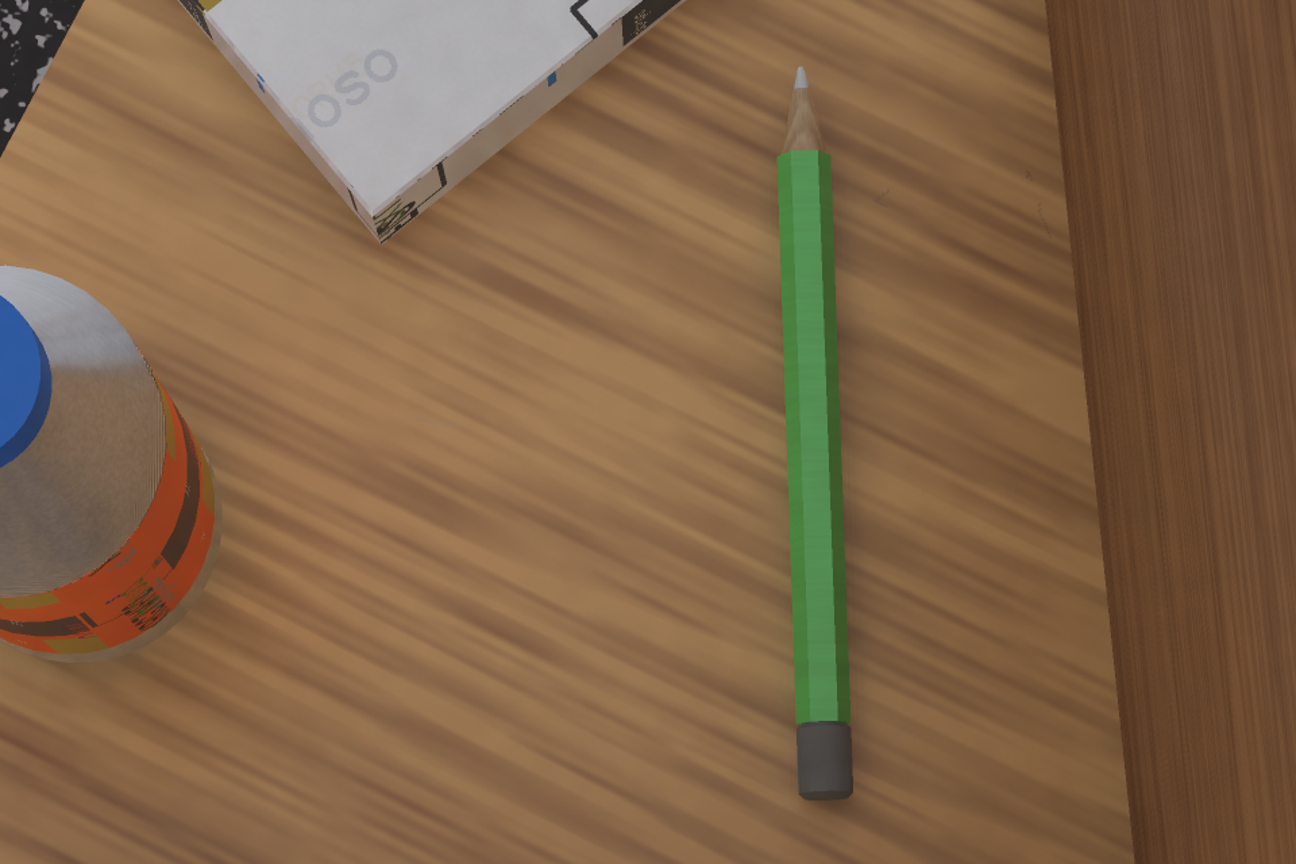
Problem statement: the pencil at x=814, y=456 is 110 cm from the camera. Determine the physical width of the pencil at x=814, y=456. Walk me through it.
Distance from the camera = 110.0 cm (given)
Edge pixels: (787, 435), (840, 433)
Size in the image = sqrt((840 - 787)^2 + (435 - 433)^2) = 53 px
Focal length: about 4510 px
Actual size = distance from the camera * size in the image / focal length = 110.0 * 53 / 4510 = 1.3 cm
